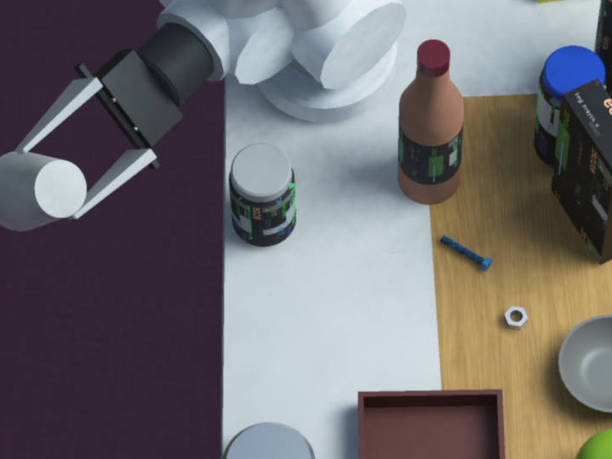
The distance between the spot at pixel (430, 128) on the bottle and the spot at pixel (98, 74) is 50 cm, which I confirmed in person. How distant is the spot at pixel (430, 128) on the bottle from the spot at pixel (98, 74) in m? It comes to 0.5 meters.
